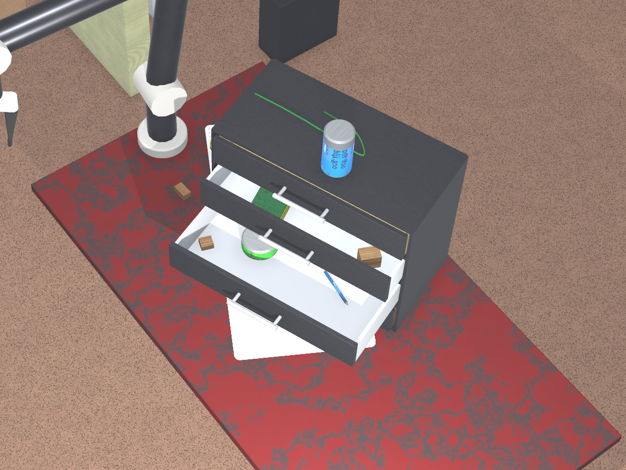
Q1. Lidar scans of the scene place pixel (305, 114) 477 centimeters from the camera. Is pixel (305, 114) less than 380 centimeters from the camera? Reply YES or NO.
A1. NO

